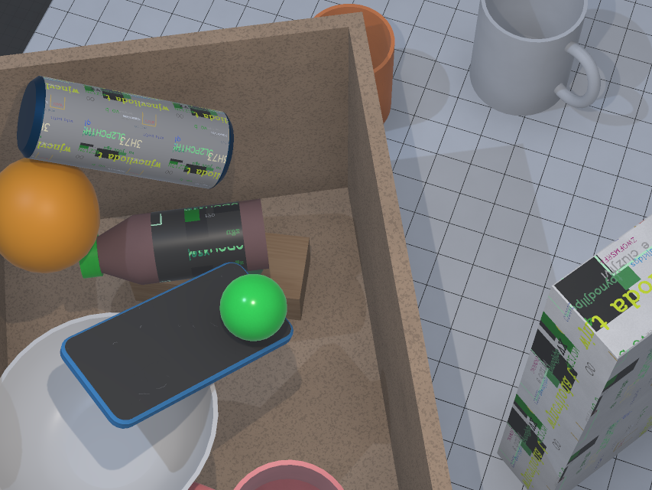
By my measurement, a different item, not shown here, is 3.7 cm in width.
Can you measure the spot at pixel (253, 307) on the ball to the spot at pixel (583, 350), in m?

0.21m

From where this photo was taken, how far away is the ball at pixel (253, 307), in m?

0.833m

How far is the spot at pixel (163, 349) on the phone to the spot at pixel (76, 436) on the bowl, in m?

0.095m

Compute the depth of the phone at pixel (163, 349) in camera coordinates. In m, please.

0.84m

